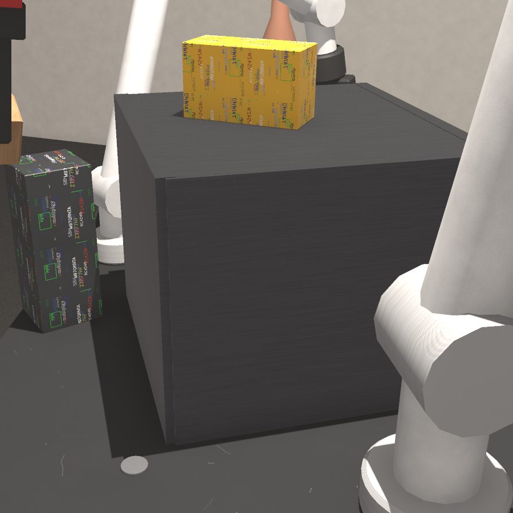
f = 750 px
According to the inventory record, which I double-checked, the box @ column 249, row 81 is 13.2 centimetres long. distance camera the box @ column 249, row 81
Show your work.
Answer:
True size = 13.2 cm, as given
Opposite edges: (183, 77), (315, 86)
Size in the image = √((315 − 183)² + (86 − 77)²) = 132 px
Distance = focal length × true size / size in the image = 750 × 13.2 / 132 = 75.0 cm
